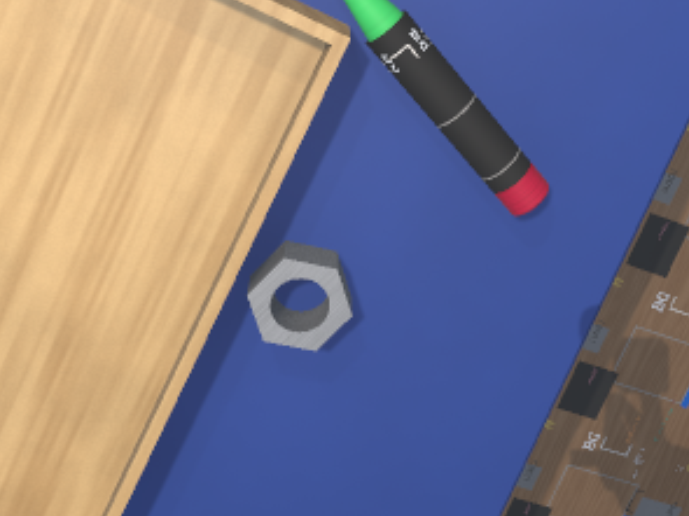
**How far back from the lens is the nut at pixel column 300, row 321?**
364 millimeters.

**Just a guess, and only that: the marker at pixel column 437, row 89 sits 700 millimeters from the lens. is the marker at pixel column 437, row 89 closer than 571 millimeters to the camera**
Yes.

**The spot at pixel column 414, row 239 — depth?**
361 millimeters.

